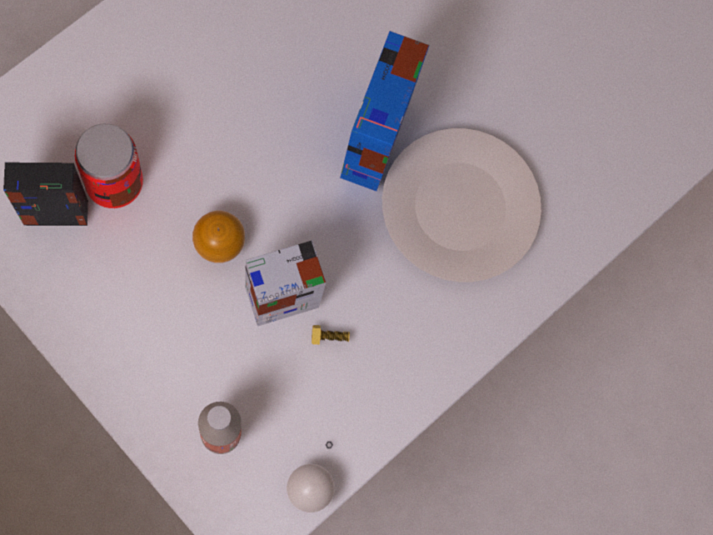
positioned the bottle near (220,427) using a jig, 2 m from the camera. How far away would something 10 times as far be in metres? 20
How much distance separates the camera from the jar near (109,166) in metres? 2.13
